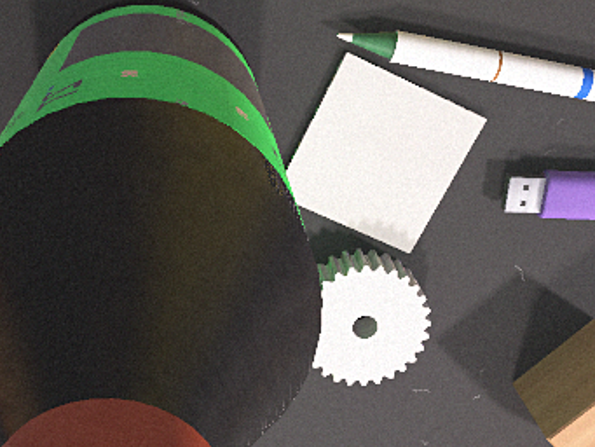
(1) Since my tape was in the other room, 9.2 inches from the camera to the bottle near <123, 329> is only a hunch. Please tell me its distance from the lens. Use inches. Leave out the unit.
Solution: 5
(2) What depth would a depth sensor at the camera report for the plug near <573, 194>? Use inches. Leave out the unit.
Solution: 12.5
